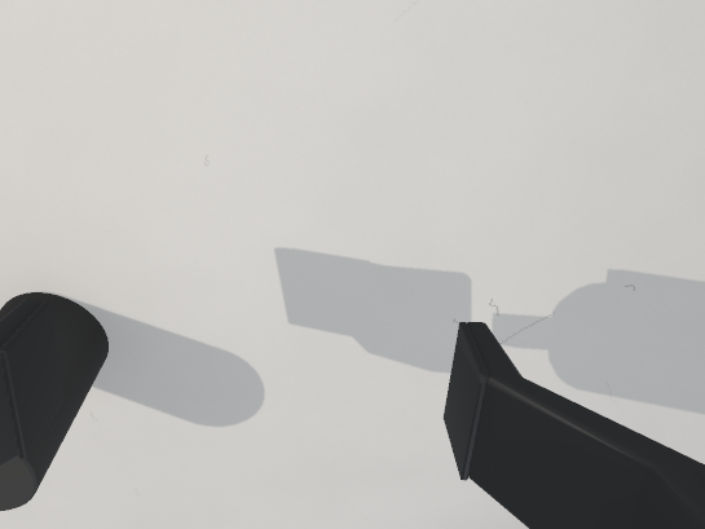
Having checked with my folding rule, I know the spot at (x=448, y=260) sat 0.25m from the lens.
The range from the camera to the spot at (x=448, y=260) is 0.25m.
